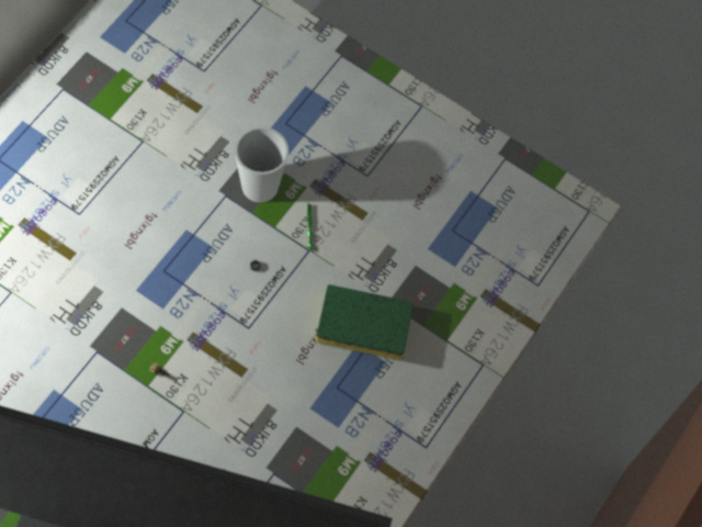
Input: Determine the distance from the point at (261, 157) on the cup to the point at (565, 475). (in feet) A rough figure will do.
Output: 3
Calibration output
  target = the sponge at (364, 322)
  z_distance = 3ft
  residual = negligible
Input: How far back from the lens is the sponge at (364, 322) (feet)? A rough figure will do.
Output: 3
